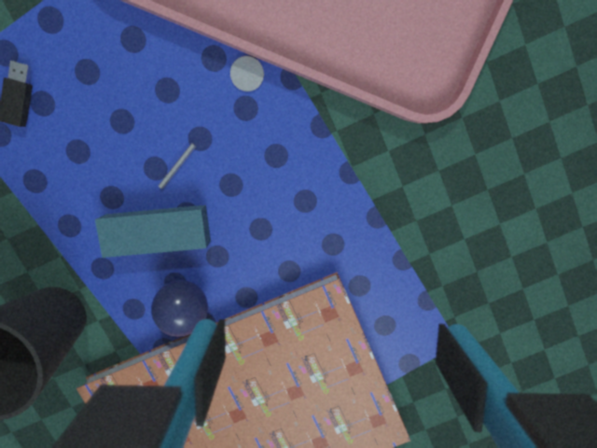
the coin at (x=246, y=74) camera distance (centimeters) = 30.5
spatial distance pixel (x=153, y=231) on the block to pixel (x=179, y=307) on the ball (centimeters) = 5.7
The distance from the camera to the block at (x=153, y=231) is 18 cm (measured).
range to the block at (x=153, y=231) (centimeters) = 18
